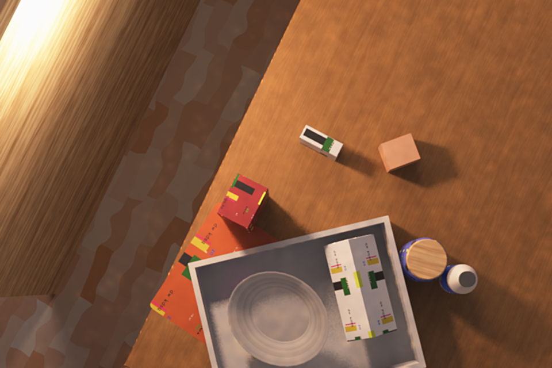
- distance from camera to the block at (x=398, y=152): 2.01 metres
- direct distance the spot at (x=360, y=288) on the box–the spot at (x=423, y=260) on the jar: 0.13 metres
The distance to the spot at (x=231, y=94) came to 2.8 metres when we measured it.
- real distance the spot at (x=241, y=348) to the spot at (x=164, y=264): 0.79 metres
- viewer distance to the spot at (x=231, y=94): 2.8 metres
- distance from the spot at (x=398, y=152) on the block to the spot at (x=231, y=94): 0.91 metres
